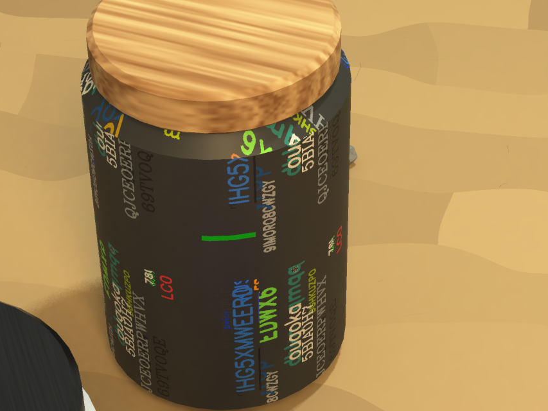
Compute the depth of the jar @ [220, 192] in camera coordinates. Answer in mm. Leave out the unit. 458
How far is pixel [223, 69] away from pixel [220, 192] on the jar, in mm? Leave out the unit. 36
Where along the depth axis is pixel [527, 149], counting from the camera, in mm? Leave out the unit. 629
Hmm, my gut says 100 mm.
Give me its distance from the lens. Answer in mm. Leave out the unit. 629
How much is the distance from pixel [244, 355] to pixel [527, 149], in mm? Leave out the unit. 181
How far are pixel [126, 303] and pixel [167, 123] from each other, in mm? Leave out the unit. 79
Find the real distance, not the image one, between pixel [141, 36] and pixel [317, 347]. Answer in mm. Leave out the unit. 121
